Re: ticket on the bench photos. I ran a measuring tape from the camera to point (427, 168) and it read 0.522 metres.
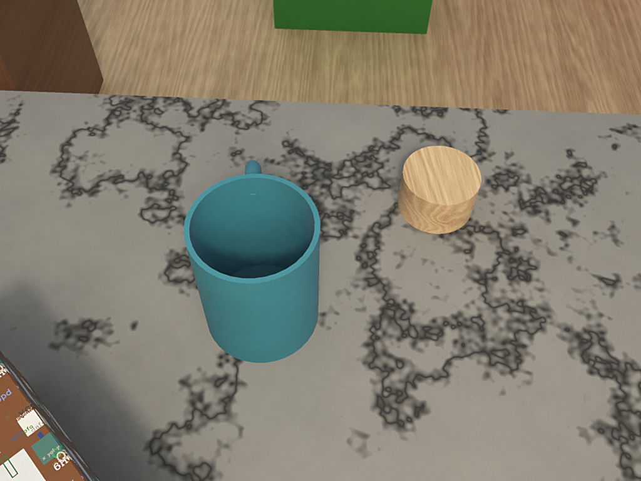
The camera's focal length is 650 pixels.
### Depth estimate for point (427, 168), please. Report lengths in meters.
0.522 metres

